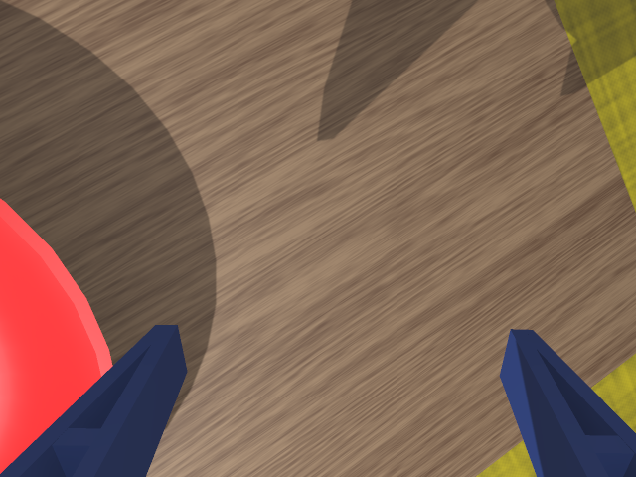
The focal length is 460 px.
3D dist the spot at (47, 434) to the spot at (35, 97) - 0.104 m
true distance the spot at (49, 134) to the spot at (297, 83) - 0.075 m
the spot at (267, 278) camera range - 0.154 m
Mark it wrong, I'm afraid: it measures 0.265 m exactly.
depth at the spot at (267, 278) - 0.265 m
